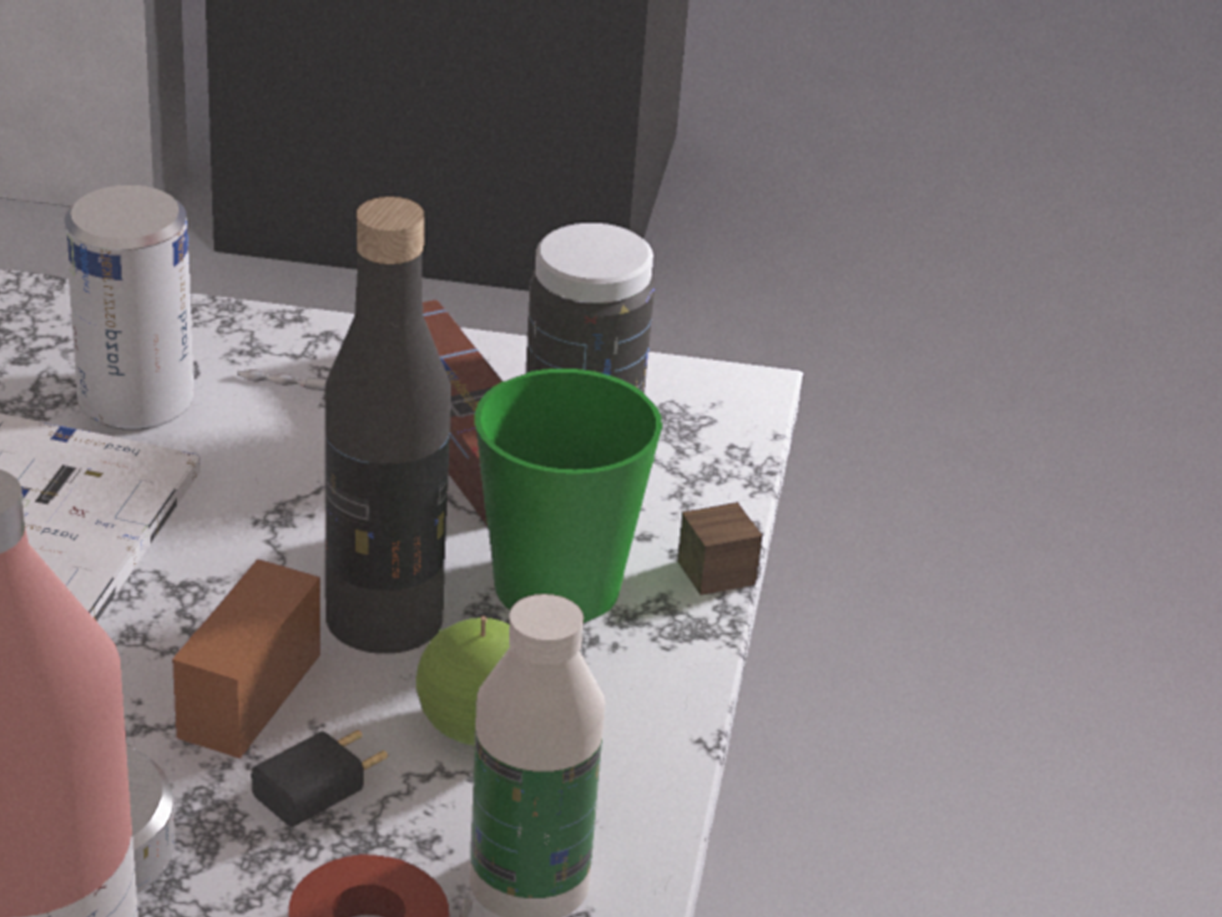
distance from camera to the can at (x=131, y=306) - 54.6 in
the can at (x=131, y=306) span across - 2.5 in
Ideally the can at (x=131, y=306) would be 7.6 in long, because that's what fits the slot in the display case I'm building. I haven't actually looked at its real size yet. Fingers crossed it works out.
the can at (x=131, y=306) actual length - 5.3 in
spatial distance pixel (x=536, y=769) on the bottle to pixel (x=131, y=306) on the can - 16.9 in
